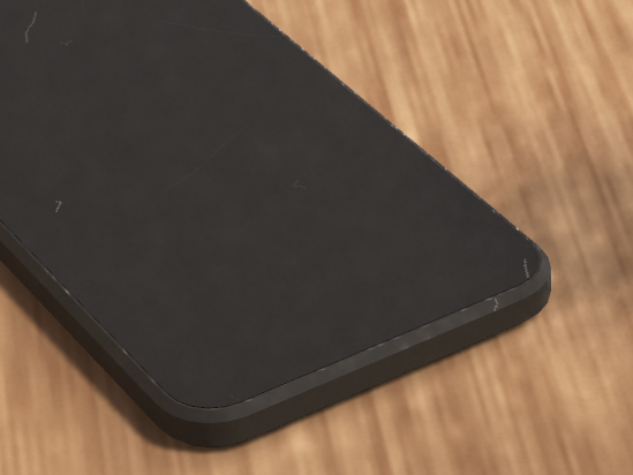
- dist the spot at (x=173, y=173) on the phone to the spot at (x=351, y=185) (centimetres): 3.3
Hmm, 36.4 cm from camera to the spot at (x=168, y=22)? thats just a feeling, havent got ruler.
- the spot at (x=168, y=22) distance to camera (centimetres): 63.8
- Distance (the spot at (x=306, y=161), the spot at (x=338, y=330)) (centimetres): 5.1
